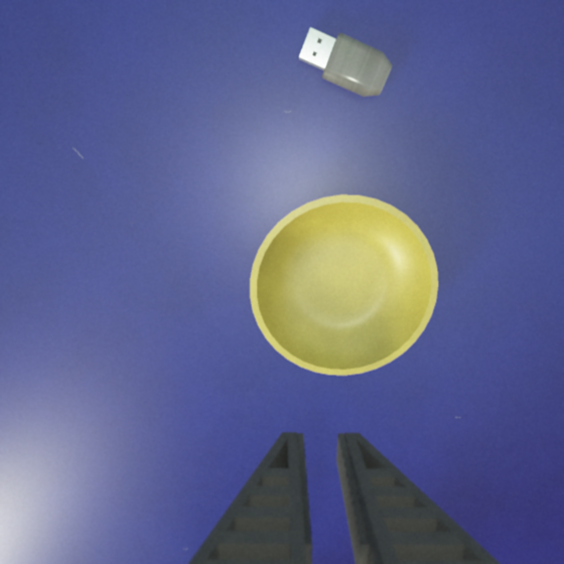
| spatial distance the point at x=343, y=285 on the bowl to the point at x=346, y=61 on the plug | 9.9 cm |
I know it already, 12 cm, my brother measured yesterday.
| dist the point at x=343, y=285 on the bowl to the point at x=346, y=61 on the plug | 12 cm |
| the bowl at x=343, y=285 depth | 24.1 cm |
